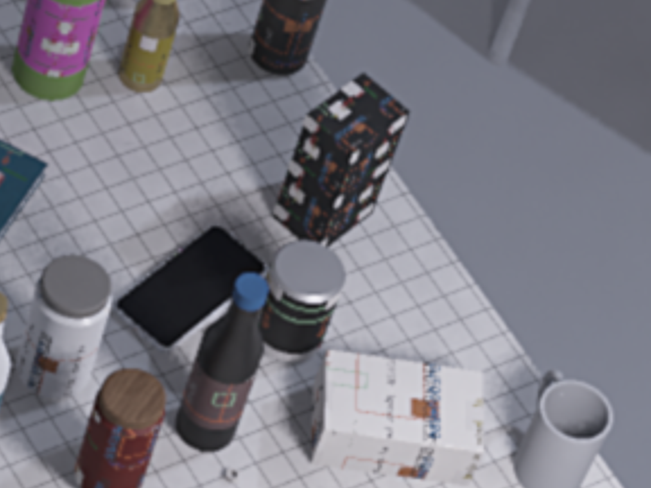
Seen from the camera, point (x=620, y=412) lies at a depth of 4.77 metres.
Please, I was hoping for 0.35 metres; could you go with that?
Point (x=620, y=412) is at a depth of 4.77 metres.
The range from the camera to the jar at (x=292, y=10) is 3.68 metres.
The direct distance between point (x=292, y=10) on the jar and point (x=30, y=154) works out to 0.31 metres.
